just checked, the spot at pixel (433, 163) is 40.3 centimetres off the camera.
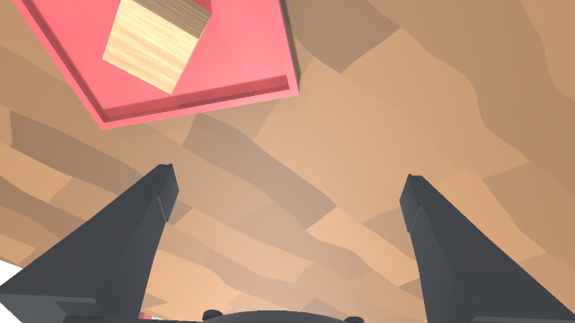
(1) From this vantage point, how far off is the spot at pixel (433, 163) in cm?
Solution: 40.3 centimetres
